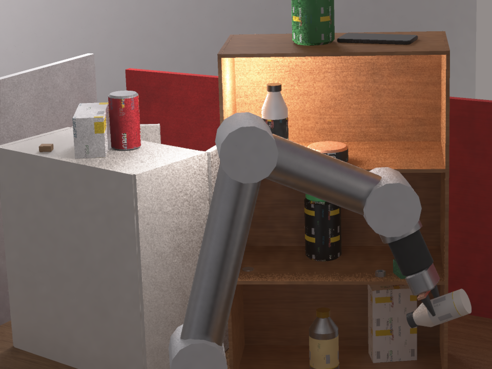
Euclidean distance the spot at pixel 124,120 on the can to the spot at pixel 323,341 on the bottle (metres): 0.64
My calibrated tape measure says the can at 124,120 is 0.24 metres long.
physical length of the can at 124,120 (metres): 0.24
